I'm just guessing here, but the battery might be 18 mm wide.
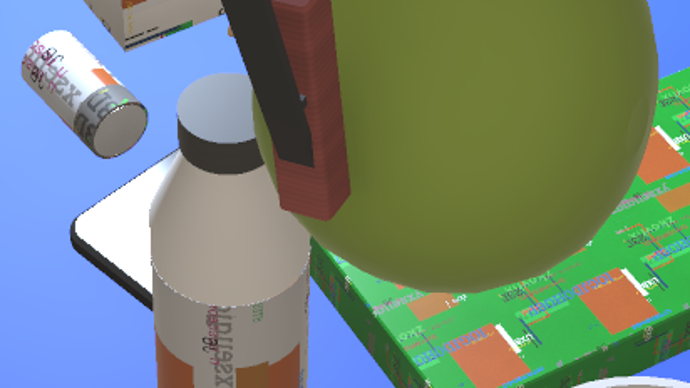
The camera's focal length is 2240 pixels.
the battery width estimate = 24 mm
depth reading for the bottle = 674 mm
